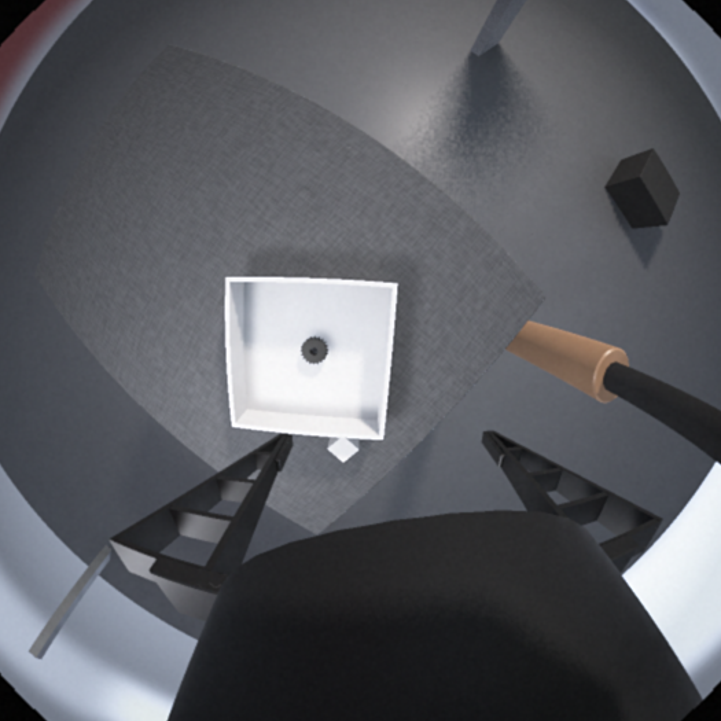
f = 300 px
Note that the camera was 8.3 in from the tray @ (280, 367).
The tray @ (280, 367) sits 8.3 in from the camera.
